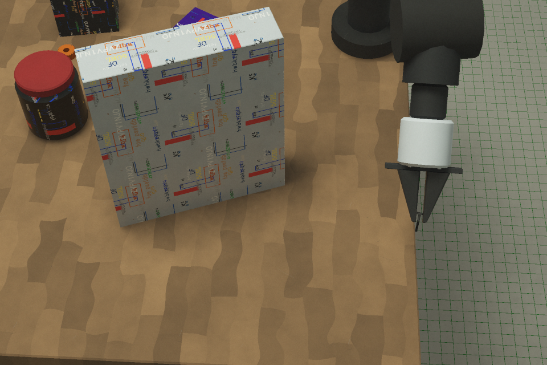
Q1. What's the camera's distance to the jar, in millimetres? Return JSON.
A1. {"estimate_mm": 1189}

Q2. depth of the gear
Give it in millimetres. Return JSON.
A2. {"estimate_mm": 1368}

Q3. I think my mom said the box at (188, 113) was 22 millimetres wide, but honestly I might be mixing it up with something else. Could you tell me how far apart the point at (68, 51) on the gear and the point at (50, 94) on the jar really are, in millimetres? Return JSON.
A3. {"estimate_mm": 200}

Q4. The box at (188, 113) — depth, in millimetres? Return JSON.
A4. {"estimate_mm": 1038}

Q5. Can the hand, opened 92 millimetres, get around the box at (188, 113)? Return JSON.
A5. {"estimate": false}

